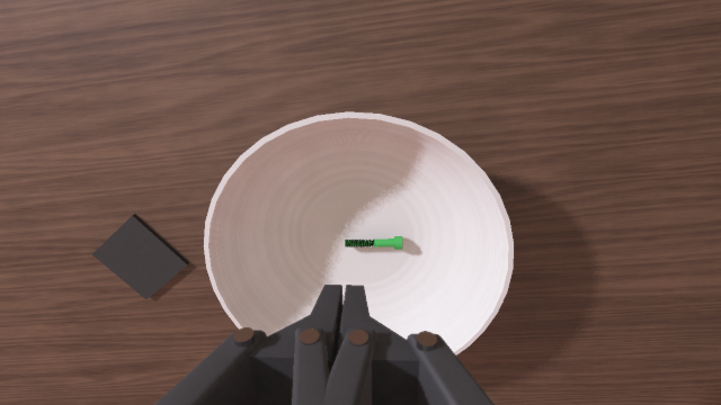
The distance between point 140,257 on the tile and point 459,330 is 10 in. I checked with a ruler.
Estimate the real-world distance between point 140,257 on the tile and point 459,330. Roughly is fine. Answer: 10 in
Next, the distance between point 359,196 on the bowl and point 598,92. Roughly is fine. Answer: 7 in
